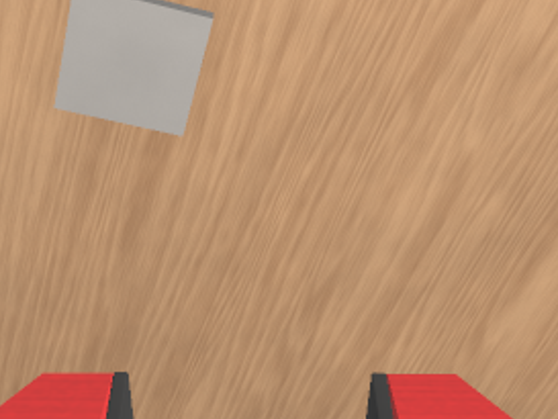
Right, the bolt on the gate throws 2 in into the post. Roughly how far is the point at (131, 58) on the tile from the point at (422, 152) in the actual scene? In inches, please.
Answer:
5.2 in
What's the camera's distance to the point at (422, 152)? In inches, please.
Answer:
15 in
